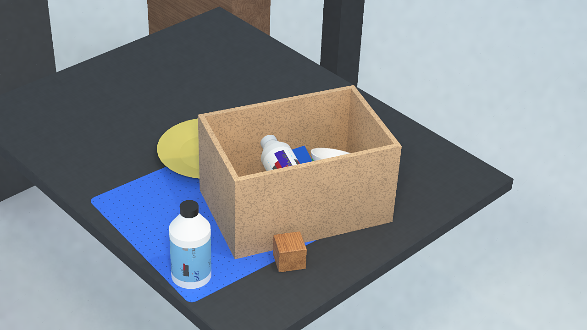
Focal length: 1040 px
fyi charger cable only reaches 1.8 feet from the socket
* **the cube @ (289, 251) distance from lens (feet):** 5.7
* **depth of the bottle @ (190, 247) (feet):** 5.5
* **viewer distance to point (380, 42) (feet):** 13.3
